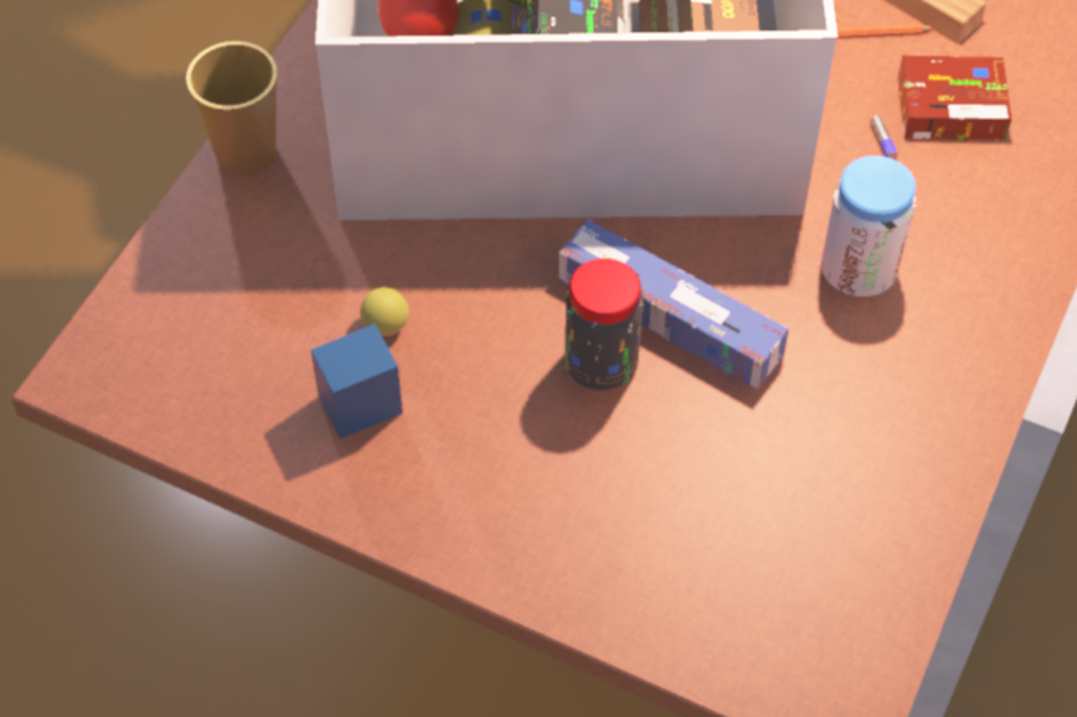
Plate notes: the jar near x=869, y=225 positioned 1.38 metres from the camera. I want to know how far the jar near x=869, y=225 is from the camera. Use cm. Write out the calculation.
Distance from the camera = 138.0 cm (your figure)
Answer: 138.0 cm
